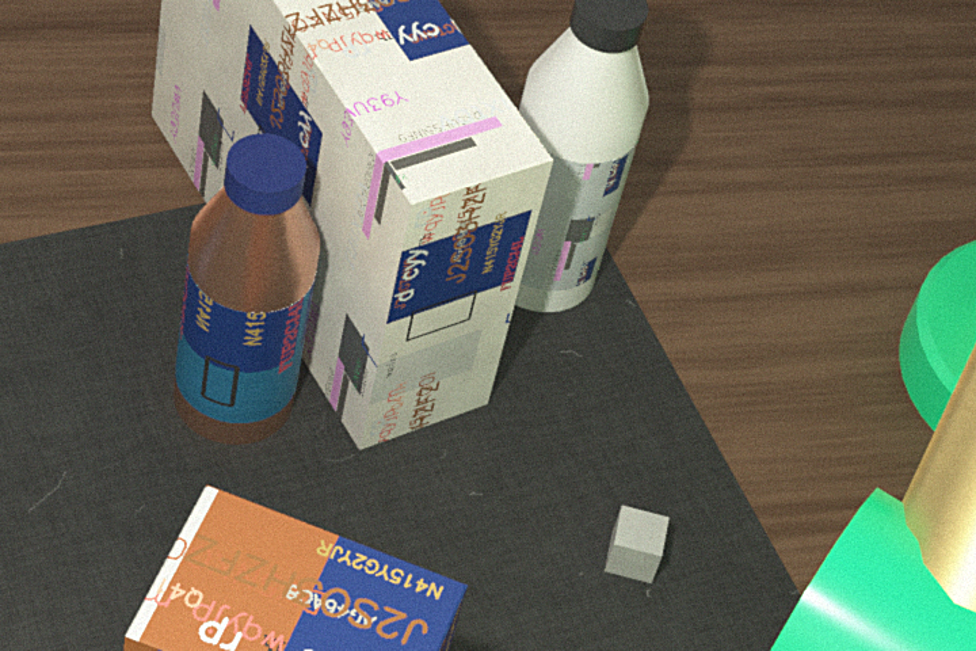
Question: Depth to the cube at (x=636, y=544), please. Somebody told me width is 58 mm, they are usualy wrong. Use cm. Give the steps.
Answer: Actual span: about 2.1 cm
Opposite edges: (612, 538), (662, 550)
Span in pixels = sqrt((662 - 612)^2 + (550 - 538)^2) = 51 px
Focal length: about 2510 px
Depth = focal length * actual span / span in pixels = 2510 * 2.1 / 51 = 103.4 cm
